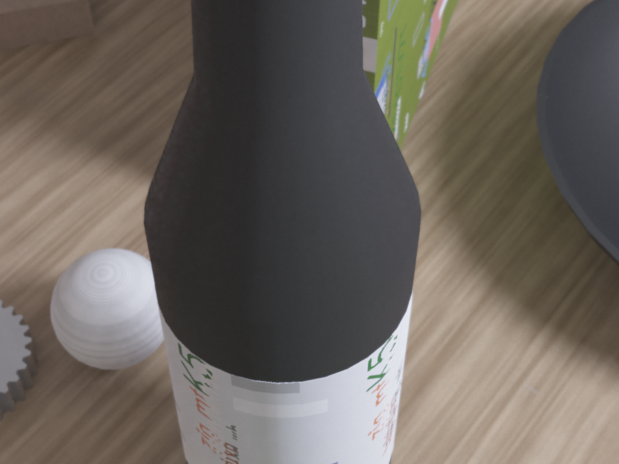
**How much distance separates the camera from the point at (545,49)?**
477 millimeters

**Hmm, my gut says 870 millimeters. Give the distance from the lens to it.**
477 millimeters

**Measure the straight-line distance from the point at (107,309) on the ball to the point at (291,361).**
128 millimeters

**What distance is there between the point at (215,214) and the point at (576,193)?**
208 millimeters

